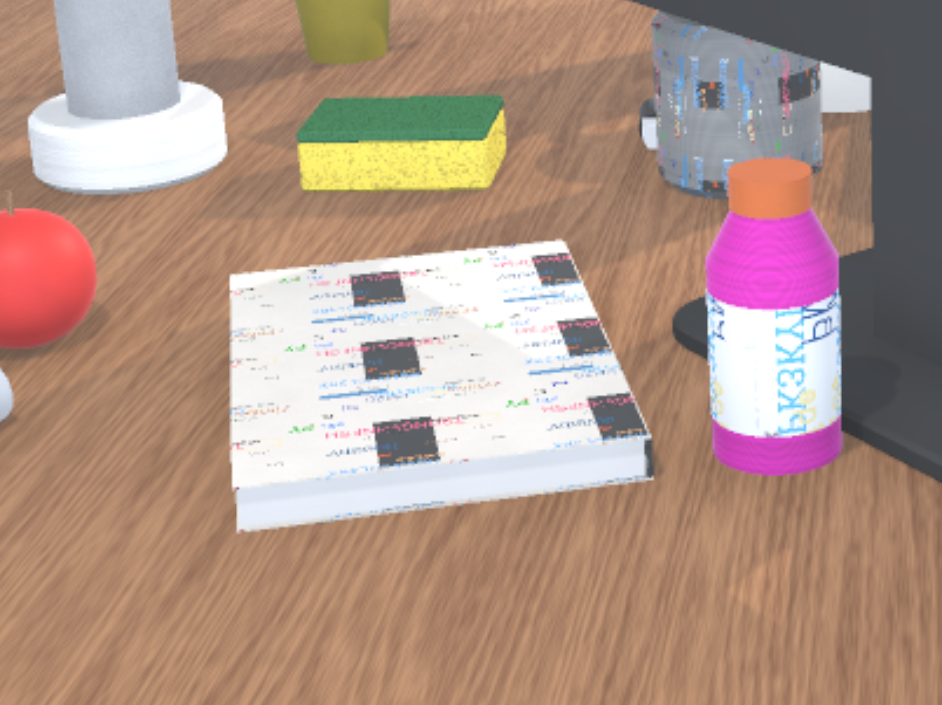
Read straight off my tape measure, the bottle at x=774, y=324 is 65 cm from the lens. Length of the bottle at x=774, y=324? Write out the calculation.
Depth ≈ 65.0 cm (given)
Edge pixels: (768, 157), (778, 473)
Size in pixels = √((778 − 768)² + (473 − 157)²) = 316 px
Focal length ≈ 2190 px
Physical size = depth × size in pixels ÷ focal length = 65.0 × 316 ÷ 2190 = 9.4 cm
